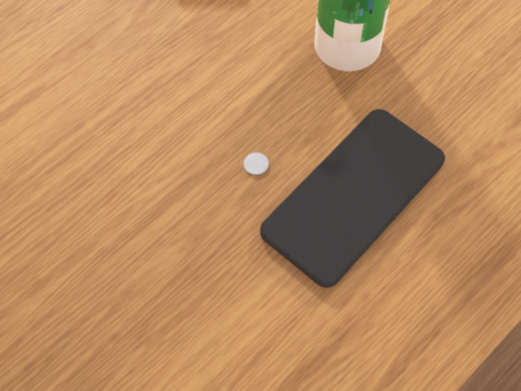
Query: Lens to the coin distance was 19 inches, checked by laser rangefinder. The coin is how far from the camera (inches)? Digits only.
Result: 19
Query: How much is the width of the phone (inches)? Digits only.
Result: 2.2
